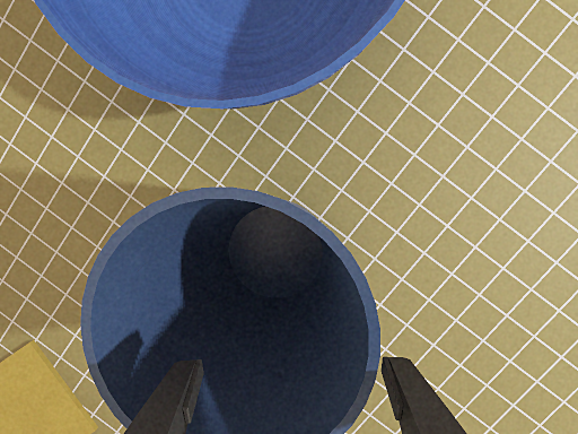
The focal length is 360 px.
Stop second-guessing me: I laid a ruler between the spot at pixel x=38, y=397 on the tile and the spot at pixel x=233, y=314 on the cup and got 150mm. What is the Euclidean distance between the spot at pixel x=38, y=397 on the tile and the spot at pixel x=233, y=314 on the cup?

150mm

